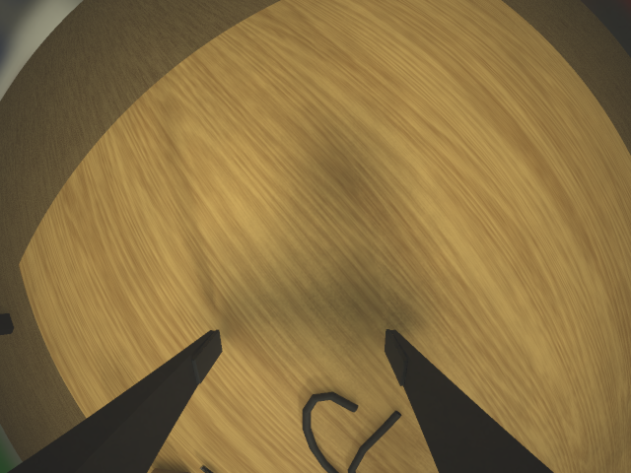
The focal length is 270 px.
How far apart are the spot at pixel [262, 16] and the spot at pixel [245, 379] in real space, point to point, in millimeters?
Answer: ~271 millimeters.
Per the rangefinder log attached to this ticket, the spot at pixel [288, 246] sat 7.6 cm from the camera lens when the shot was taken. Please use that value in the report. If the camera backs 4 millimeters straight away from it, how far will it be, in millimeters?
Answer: 80 millimeters.
